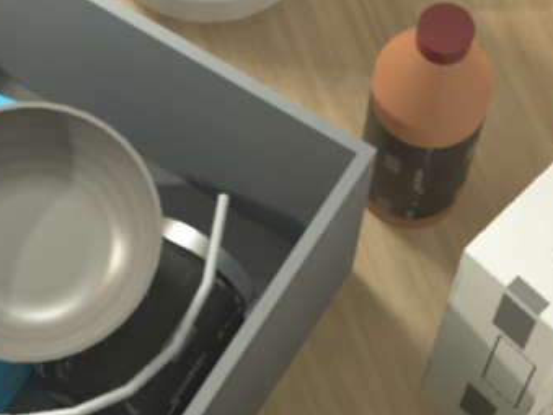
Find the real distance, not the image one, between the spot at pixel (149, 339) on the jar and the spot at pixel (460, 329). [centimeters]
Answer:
16.8
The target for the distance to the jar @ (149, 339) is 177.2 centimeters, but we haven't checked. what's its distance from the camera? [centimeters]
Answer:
116.2
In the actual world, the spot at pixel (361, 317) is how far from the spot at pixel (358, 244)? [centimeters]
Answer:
4.6
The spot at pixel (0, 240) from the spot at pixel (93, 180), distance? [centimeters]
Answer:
5.9
